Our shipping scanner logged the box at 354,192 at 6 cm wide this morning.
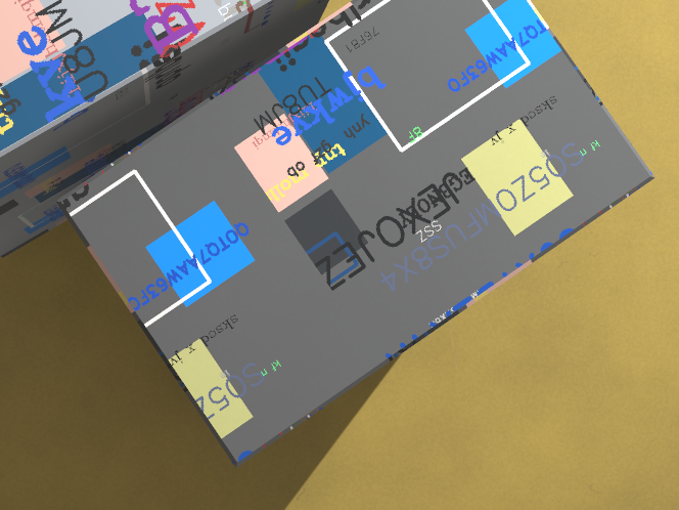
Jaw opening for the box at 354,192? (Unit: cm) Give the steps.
Real size = 6.0 cm (given)
Answer: 6.0 cm
